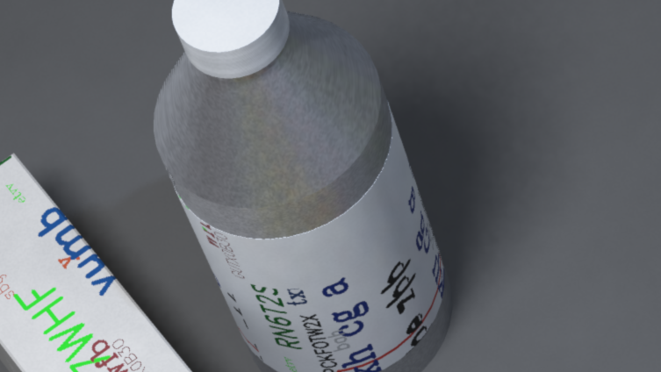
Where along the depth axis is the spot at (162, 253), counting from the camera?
109.3 cm

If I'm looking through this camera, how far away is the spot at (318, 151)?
94.8 cm

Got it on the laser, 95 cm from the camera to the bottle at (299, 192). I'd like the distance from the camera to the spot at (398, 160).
98.4 cm

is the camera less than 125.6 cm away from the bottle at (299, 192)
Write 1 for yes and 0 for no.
1

